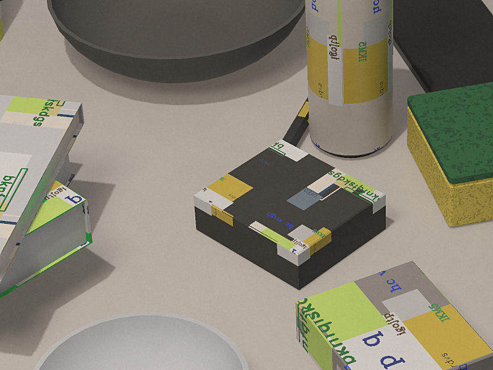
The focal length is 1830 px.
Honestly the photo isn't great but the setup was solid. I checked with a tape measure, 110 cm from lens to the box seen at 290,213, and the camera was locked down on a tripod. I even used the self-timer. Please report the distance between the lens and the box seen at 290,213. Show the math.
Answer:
Depth = 110.0 cm (your figure)
There's nothing to calculate: the depth is 110.0 cm.
